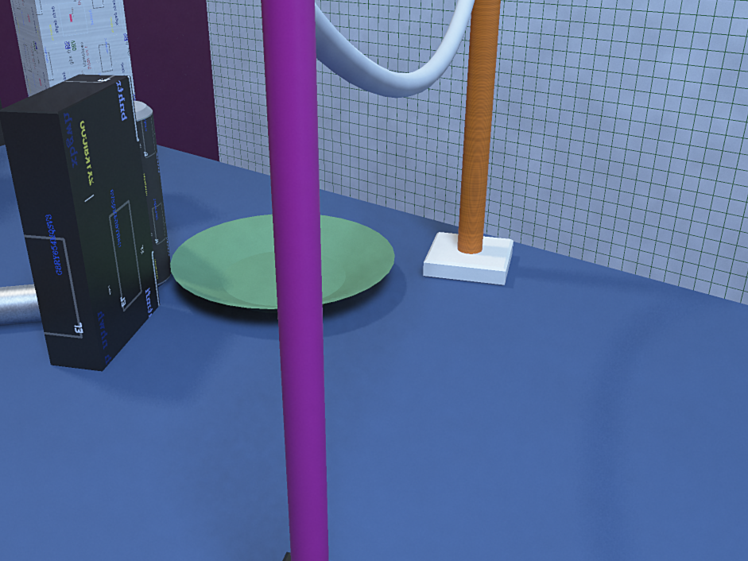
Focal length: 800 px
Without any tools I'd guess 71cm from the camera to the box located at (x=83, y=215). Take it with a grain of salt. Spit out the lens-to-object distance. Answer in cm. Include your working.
True size ≈ 17.8 cm
Edge pixels: (63, 81), (100, 370)
Size in pixels = √((100 - 63)² + (370 - 81)²) = 291 px
Distance from the camera = focal length · true size / size in pixels = 800 · 17.8 / 291 = 48.9 cm
